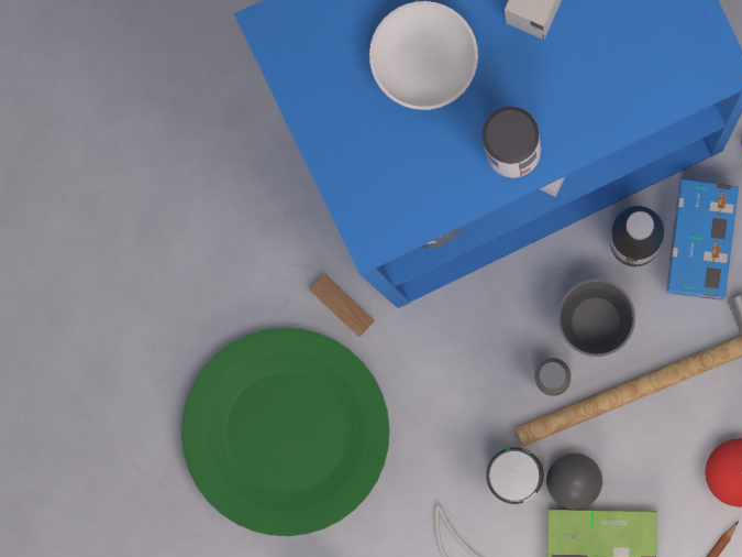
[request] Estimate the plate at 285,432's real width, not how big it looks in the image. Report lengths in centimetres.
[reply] 24
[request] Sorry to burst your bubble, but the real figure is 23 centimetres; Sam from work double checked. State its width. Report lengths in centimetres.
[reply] 23
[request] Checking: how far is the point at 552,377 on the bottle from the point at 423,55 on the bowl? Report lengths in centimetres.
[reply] 55
